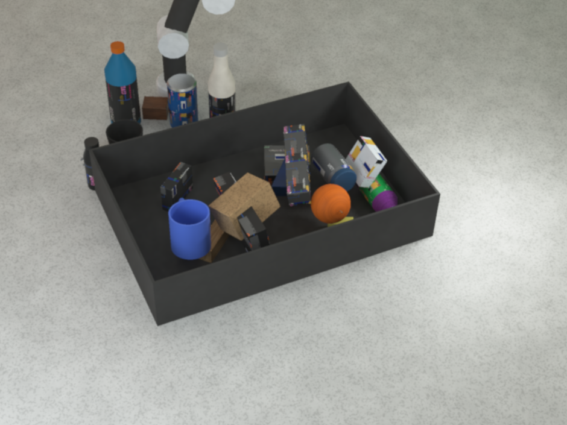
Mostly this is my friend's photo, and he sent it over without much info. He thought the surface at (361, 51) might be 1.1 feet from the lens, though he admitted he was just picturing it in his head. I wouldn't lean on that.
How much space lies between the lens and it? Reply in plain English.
That's 8.2 feet.
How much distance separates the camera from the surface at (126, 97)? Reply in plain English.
Its depth is about 7.2 feet.
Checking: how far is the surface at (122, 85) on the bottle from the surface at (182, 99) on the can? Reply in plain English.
It's about 0.4 feet.
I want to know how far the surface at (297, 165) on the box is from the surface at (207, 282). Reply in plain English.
It's about 1.1 feet.
